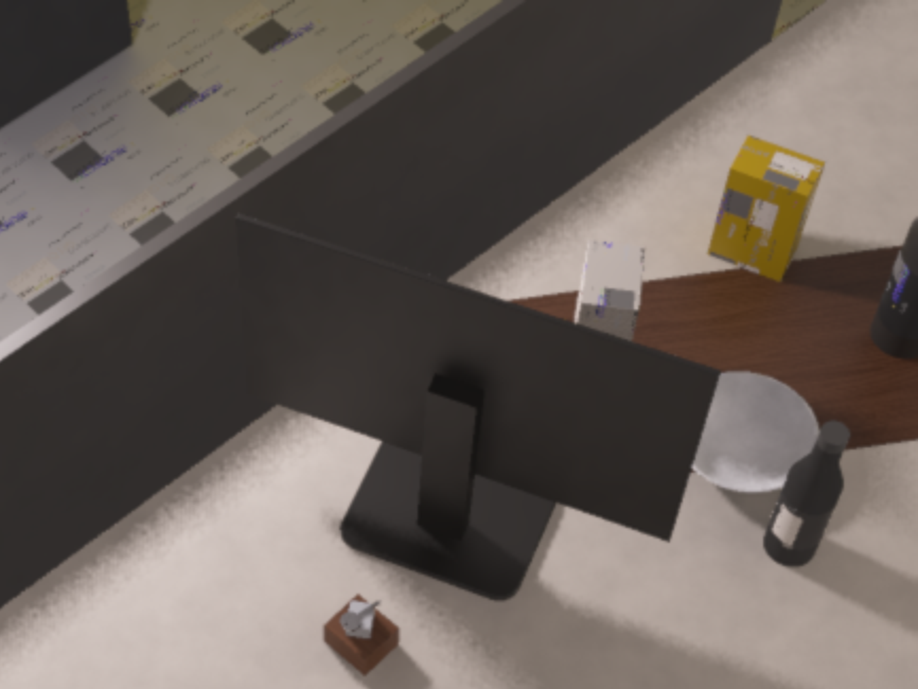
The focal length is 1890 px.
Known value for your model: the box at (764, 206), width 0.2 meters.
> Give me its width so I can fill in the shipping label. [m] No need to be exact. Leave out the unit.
0.2
